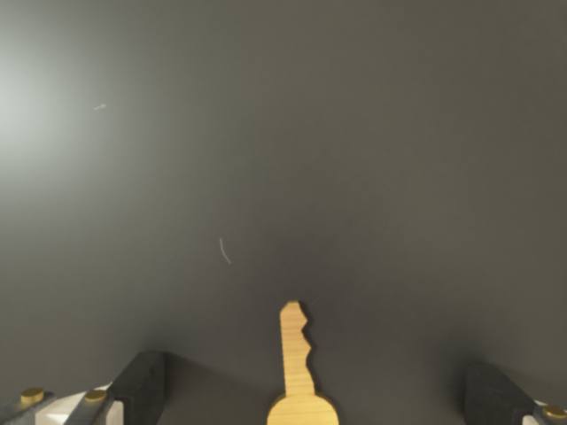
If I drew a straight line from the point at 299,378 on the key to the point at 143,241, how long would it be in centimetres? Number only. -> 6.3
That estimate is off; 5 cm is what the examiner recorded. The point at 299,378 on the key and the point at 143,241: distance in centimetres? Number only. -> 5
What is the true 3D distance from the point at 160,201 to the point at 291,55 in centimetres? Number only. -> 4.7
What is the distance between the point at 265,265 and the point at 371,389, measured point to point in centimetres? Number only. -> 4
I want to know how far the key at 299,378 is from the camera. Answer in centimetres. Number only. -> 9.7
